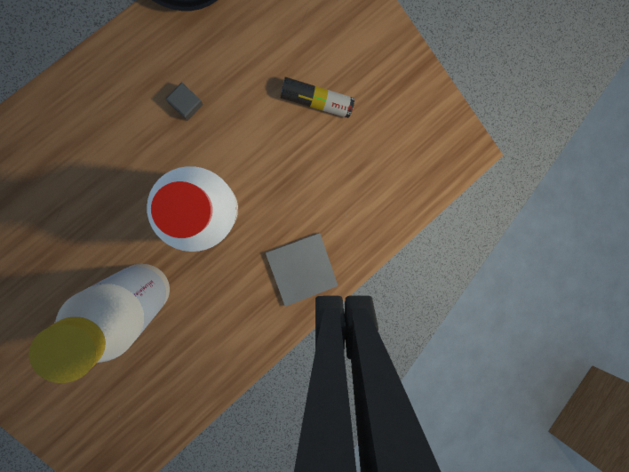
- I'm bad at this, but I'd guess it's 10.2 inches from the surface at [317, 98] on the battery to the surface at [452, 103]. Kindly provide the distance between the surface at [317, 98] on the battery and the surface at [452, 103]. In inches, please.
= 5.6
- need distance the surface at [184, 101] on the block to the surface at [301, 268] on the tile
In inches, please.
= 6.9
